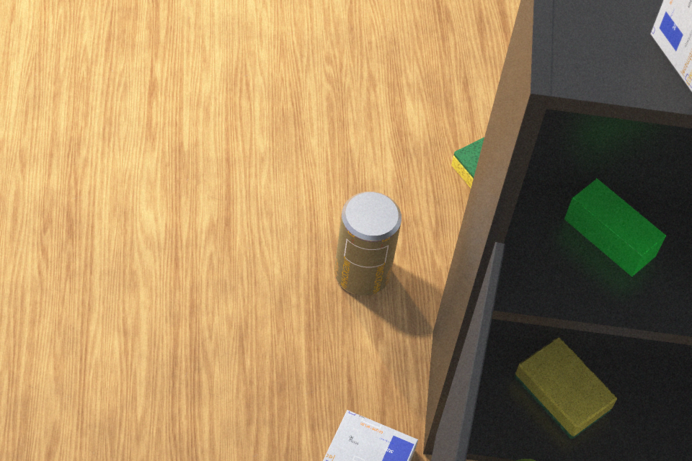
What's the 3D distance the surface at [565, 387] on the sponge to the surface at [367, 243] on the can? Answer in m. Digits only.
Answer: 0.266
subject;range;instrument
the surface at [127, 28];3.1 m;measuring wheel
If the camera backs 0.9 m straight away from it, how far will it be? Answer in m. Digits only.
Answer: 4
